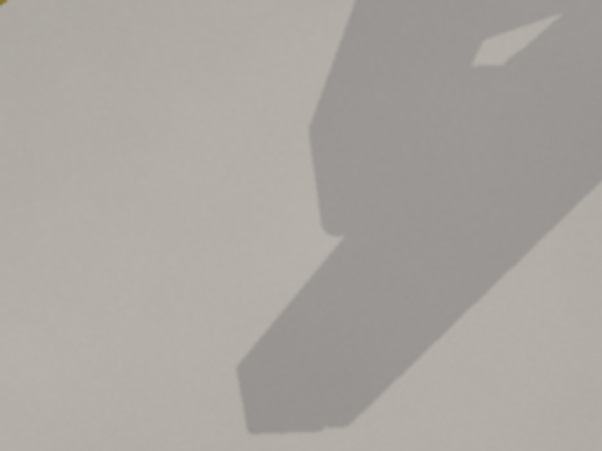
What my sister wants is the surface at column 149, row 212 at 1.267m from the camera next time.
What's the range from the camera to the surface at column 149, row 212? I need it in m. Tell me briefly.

The depth is 0.152m.

